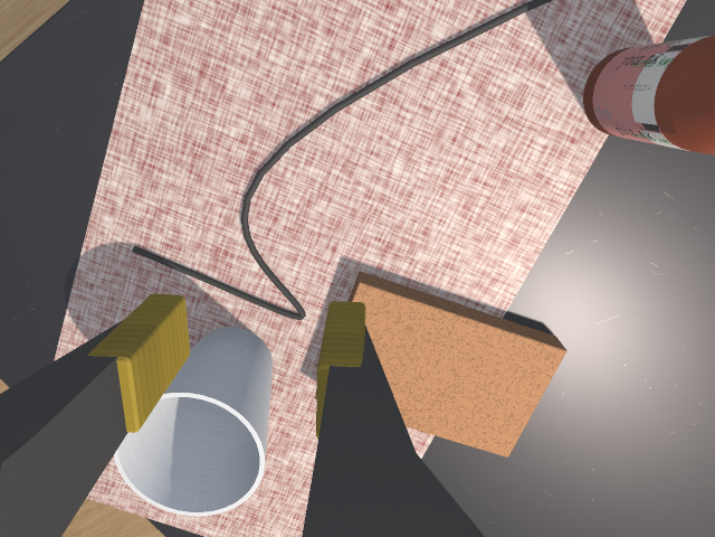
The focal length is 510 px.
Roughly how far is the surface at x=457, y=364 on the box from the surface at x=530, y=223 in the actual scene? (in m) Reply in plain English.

They're about 0.114 m apart.

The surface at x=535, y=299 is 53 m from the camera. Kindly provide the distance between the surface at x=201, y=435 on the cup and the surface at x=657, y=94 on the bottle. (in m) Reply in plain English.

I get 0.351 m.

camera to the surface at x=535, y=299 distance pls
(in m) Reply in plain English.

Roughly 0.381 m. The 53 m figure must have the wrong number or unit.

